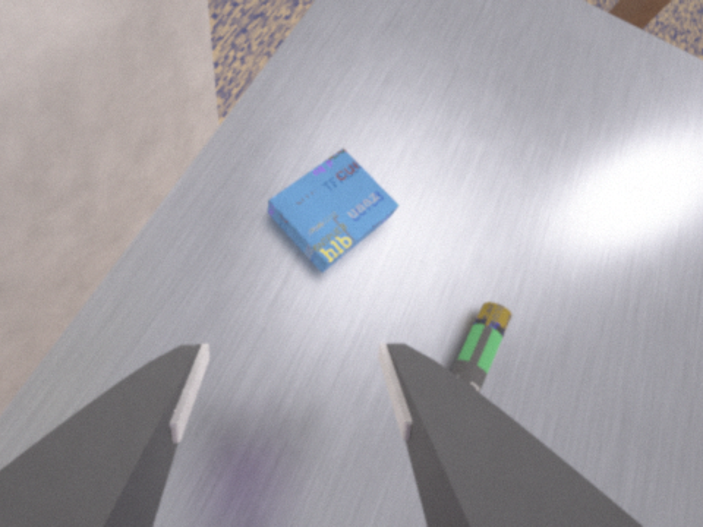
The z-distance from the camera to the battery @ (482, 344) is 0.289 m.
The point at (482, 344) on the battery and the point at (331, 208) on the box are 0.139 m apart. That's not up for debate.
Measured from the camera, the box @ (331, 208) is 0.297 m away.
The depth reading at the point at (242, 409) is 0.256 m.
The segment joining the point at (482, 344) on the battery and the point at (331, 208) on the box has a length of 0.139 m.
